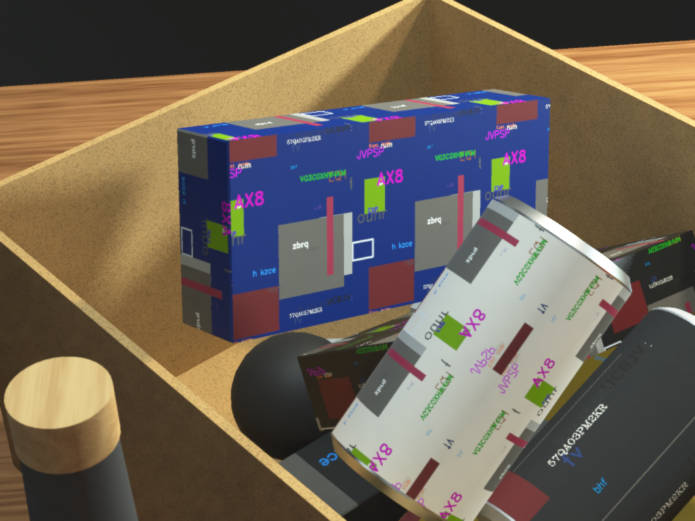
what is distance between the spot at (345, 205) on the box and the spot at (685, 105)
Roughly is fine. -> The distance is about 49 cm.
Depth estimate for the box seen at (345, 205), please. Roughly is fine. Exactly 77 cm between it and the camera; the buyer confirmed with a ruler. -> Using the given value, 77 cm.
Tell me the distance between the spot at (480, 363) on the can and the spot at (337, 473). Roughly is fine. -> 21 cm
